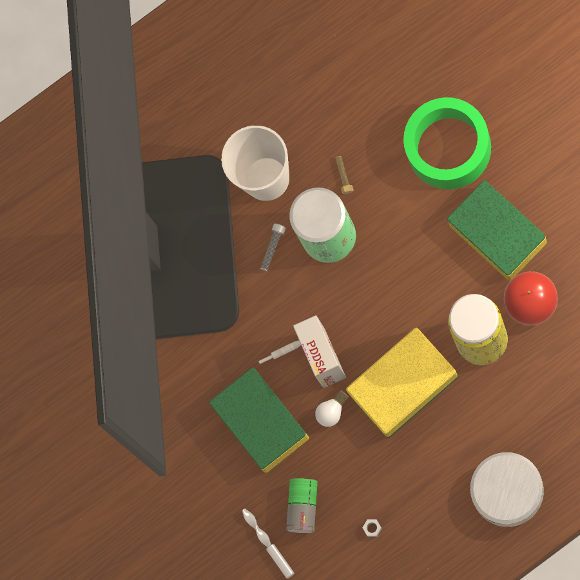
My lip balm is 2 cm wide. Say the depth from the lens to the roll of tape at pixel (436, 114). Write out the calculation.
Physical size ≈ 10.1 cm
Edge pixels: (407, 155), (488, 131)
Size in pixels = √((488 - 407)² + (155 - 131)²) = 84 px
Focal length ≈ 3130 px
Depth = focal length × physical size / size in pixels = 3130 × 10.1 / 84 = 376.3 cm
